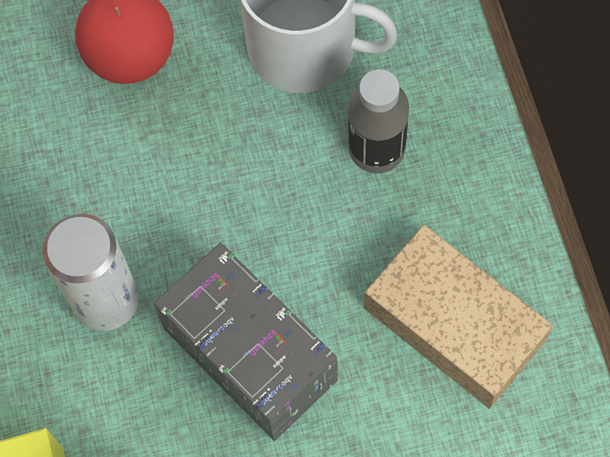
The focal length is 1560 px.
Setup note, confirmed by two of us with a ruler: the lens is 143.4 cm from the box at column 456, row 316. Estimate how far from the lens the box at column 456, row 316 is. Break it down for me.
Distance from the camera = 143.4 cm (from the question)
Answer: 143.4 cm
